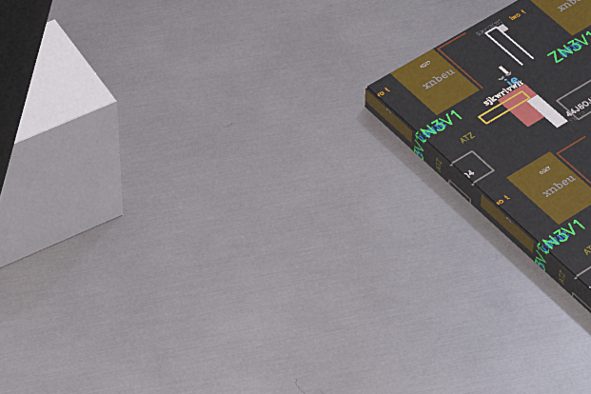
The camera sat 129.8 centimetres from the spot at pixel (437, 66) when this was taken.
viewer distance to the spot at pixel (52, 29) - 122.3 centimetres
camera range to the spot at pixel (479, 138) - 126.8 centimetres
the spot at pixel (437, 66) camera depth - 129.8 centimetres
